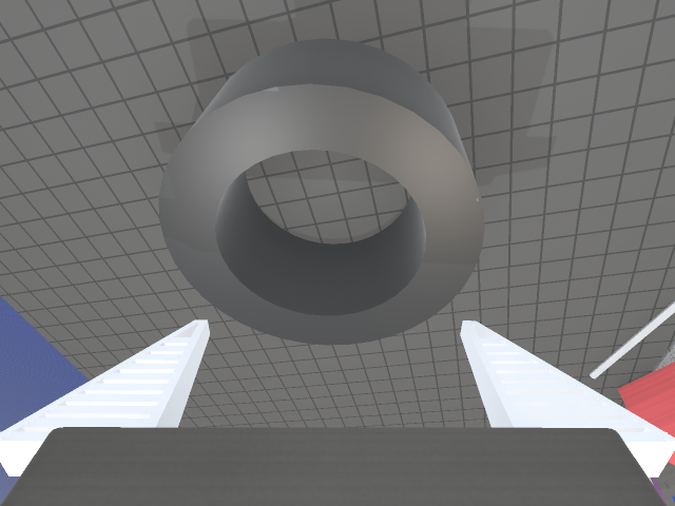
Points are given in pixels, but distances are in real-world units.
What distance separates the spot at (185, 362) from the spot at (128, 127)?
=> 11.7 cm
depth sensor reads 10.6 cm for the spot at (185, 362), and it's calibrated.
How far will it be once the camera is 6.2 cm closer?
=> 4.4 cm
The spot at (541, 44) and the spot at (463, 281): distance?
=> 8.3 cm
